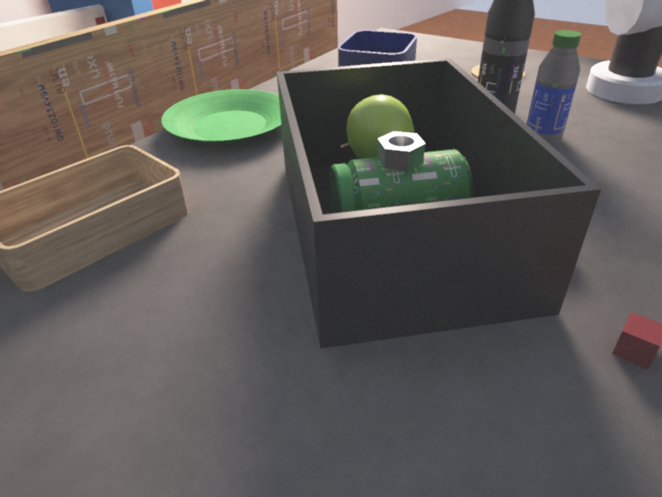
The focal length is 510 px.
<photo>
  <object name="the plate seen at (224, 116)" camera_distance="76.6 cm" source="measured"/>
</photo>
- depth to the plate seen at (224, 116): 76.6 cm
